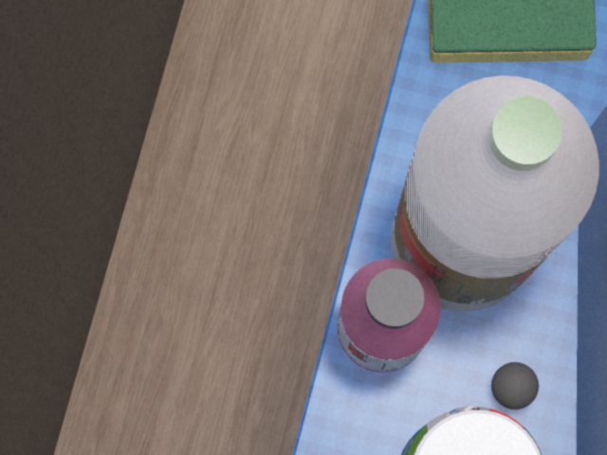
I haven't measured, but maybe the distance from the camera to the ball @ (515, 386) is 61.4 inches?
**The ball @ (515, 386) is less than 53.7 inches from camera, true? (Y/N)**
Y

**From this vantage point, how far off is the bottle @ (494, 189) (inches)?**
Approx. 30.6 inches

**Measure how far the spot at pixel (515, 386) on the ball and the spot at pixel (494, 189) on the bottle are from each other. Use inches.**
Approx. 10.2 inches

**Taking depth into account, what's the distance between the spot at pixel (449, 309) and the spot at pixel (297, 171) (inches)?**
Approx. 35.6 inches

